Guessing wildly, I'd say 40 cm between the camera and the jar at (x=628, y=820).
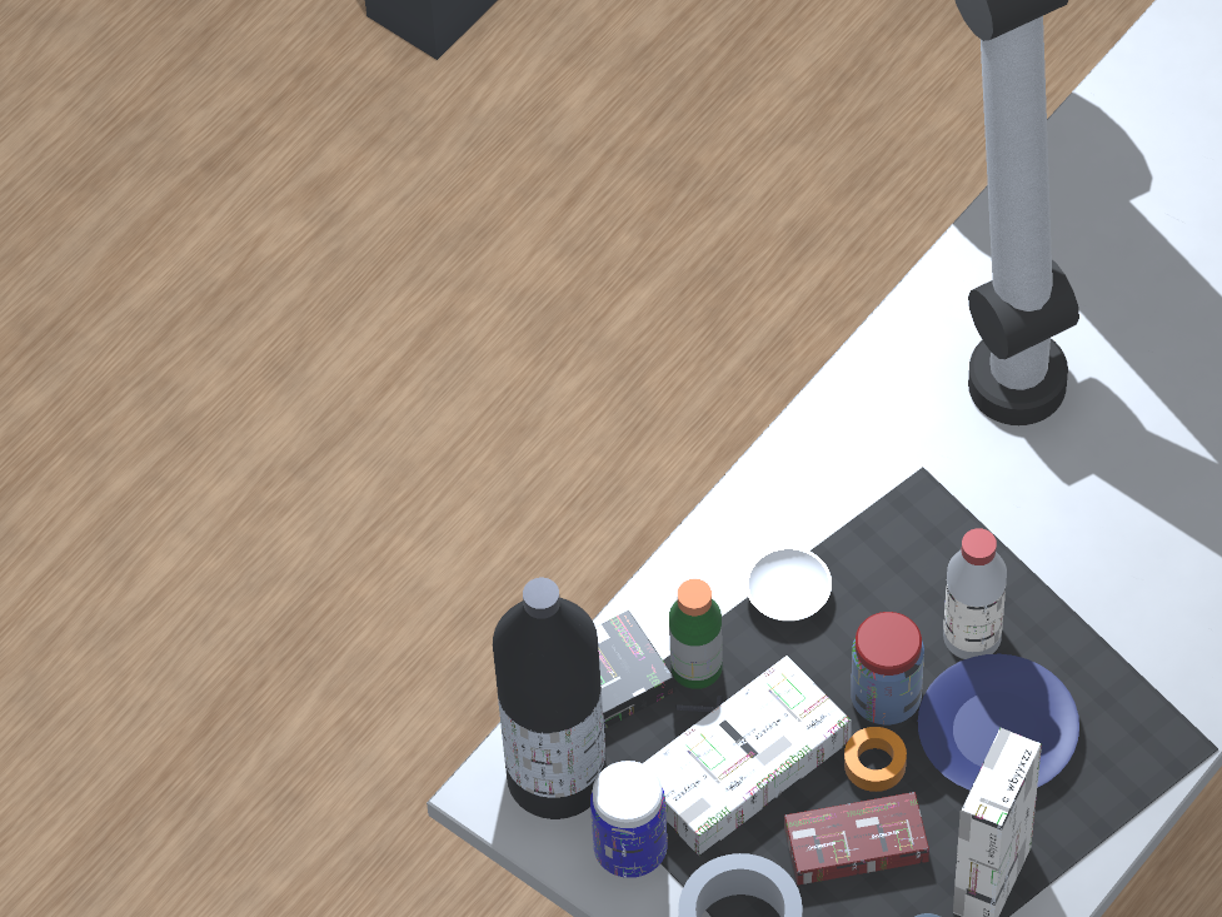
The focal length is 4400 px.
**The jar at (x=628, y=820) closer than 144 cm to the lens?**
No.

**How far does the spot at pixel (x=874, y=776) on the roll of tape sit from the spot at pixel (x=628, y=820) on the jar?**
24 cm.

